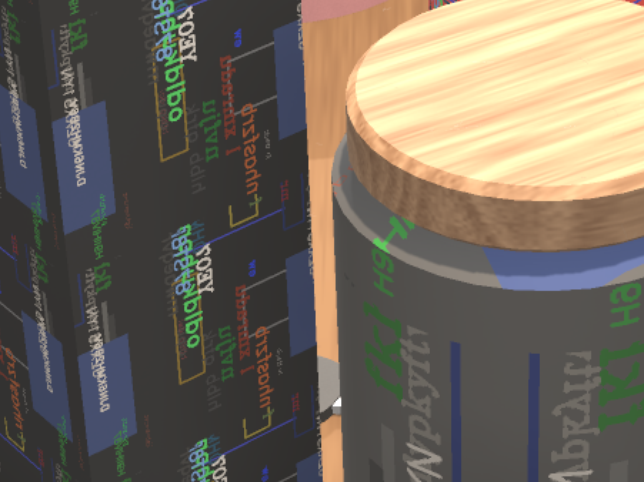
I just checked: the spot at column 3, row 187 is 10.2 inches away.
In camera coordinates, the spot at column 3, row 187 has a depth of 10.2 inches.
